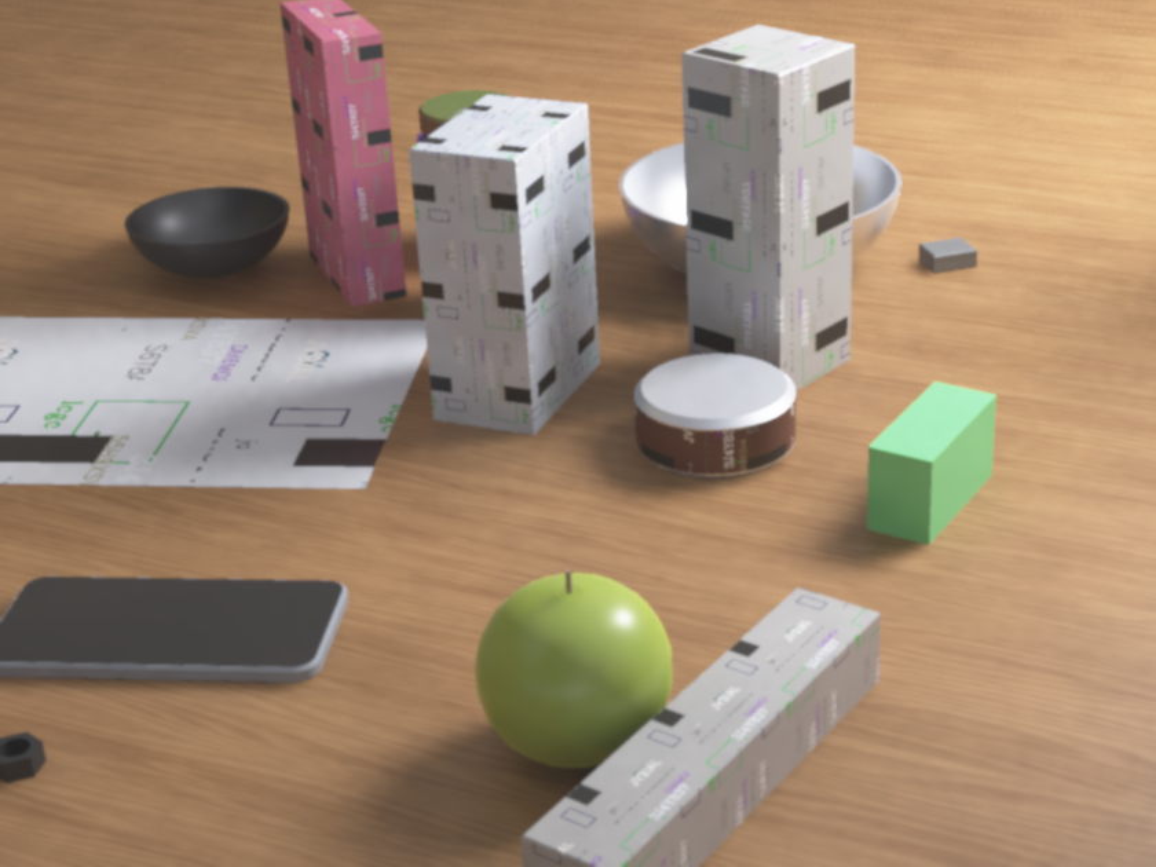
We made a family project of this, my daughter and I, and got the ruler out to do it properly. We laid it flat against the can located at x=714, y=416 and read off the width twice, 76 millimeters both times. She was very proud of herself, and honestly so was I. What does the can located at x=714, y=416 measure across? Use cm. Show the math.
Real size ~ 7.6 cm (from the question)
No estimate is needed, so the answer is 7.6 cm.
